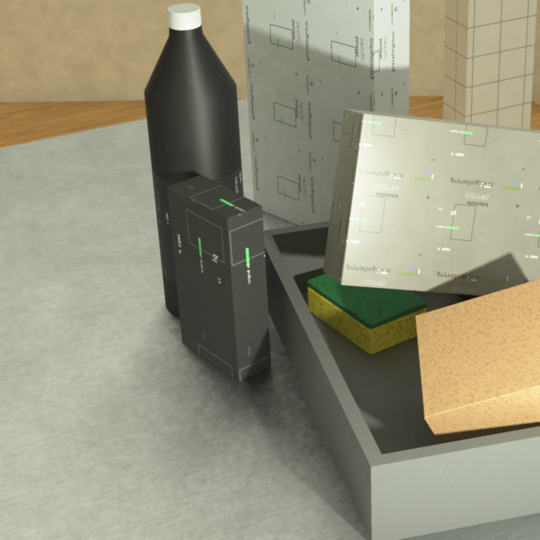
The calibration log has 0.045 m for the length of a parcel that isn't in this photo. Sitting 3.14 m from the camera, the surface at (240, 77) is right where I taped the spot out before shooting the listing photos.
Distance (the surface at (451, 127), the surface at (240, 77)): 2.33 m.
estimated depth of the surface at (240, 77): 3.14 m.
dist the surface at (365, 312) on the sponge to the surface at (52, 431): 0.24 m.
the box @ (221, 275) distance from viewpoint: 0.88 m.
